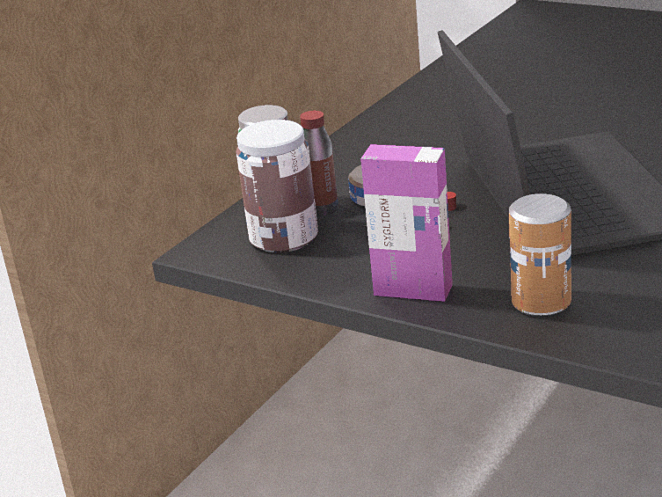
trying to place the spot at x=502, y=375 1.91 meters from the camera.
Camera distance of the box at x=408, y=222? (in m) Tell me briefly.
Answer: Approximately 1.32 meters.
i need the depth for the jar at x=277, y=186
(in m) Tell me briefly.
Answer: Maybe 1.45 meters.
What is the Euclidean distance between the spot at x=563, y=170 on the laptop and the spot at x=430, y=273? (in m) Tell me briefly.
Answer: Somewhere around 0.35 meters.
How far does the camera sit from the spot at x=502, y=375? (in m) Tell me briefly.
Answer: The spot at x=502, y=375 sits about 2.26 meters away.
